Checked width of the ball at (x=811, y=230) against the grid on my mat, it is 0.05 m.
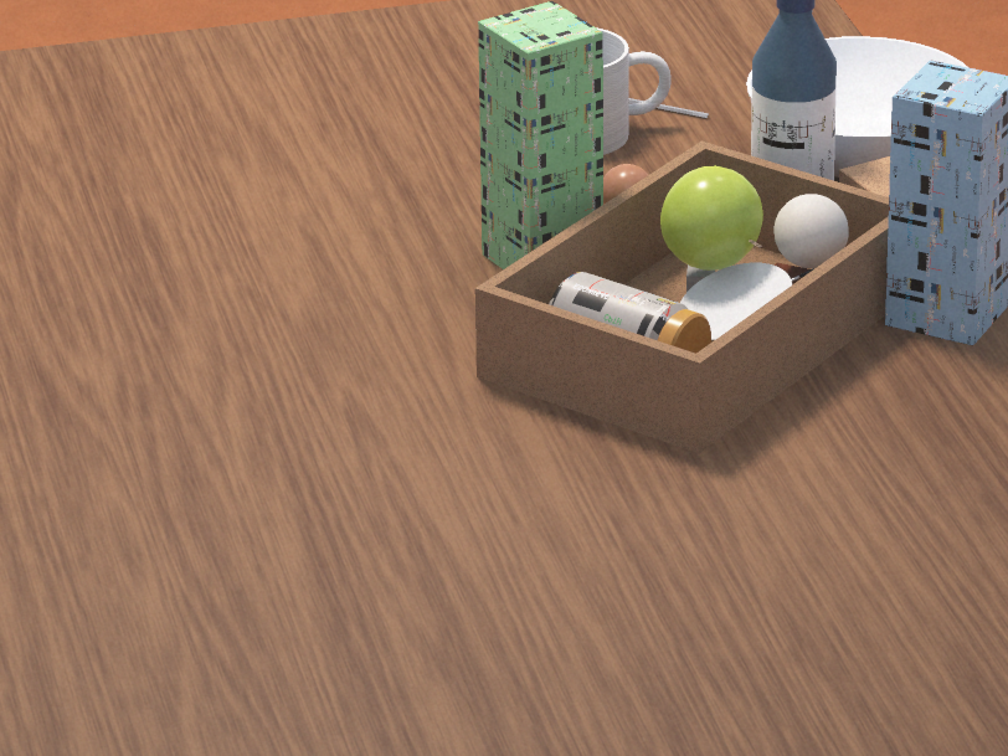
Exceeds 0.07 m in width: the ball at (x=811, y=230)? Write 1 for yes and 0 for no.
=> 0
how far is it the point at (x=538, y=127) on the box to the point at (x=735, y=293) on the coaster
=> 0.18 m.
